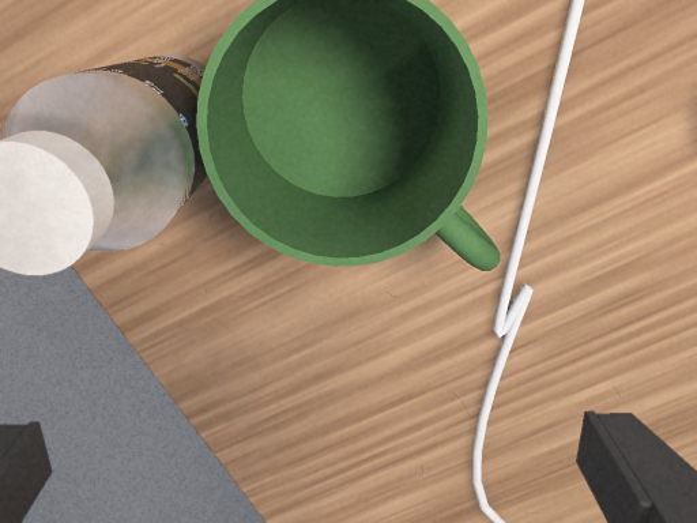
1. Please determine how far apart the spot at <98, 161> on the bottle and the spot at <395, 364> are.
19.3 centimeters
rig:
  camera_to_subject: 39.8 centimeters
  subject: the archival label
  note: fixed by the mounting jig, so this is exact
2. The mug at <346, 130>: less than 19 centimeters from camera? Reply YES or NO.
NO
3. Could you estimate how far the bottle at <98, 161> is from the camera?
14.1 centimeters
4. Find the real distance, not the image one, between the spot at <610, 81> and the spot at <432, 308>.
12.5 centimeters
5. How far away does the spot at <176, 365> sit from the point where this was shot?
29.7 centimeters
